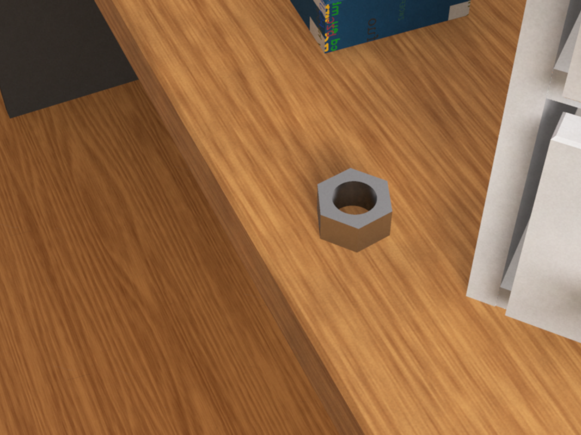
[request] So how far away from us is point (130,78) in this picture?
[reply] ~1356 mm
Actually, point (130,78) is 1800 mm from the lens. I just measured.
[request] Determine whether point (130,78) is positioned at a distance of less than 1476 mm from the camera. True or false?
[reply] false
